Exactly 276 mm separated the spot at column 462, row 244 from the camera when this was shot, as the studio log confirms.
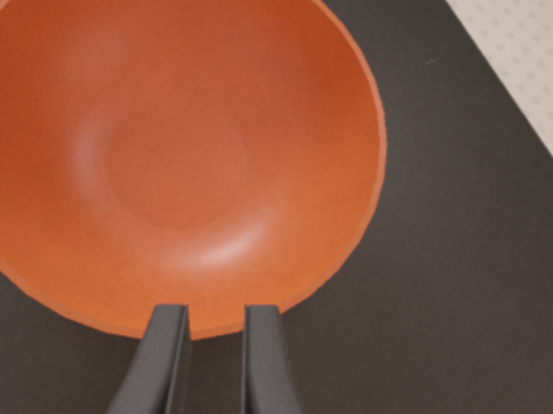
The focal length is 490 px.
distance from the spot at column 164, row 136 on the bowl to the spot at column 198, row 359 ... 113 mm
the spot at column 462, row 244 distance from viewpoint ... 276 mm
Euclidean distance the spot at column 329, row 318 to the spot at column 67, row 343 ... 126 mm
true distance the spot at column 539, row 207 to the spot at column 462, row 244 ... 58 mm
